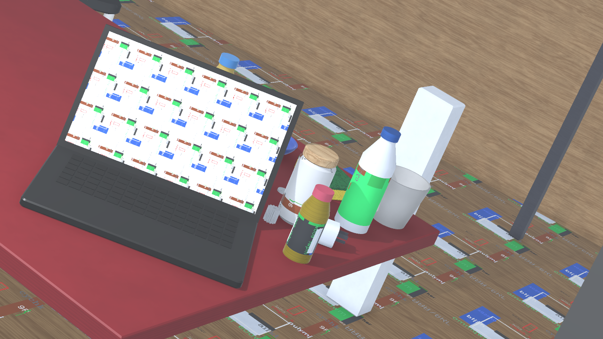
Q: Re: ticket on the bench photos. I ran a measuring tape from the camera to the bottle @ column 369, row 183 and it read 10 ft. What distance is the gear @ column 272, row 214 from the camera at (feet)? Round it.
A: 10
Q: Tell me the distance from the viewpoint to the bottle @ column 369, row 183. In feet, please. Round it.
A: 10
